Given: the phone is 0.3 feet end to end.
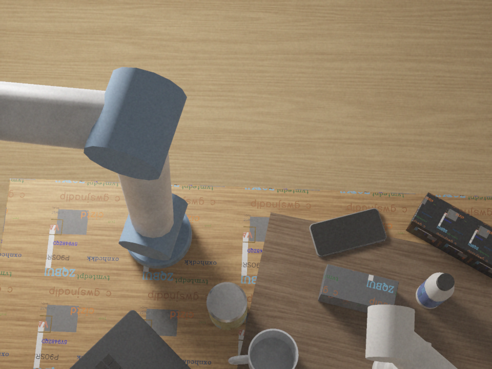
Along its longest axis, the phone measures 0.3 feet.
